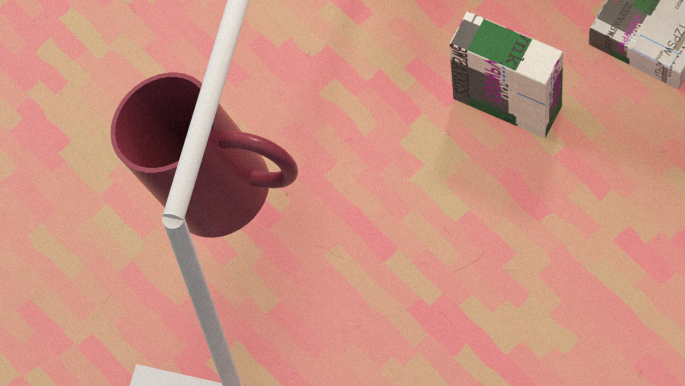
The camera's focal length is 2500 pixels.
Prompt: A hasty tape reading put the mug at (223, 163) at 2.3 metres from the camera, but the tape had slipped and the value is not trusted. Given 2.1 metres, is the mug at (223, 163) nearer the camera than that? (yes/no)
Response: yes

